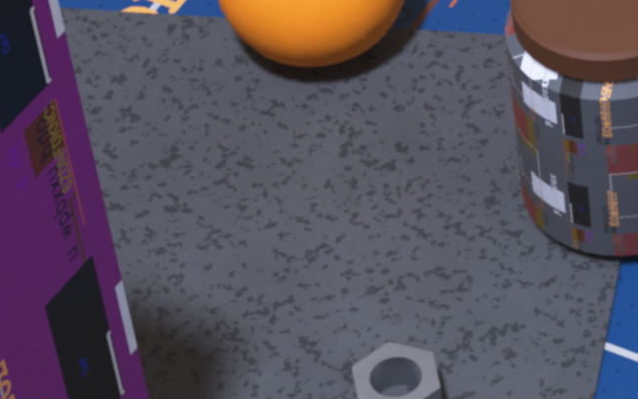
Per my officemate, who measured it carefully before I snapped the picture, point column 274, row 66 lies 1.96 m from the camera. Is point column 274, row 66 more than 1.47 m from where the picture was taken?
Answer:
yes
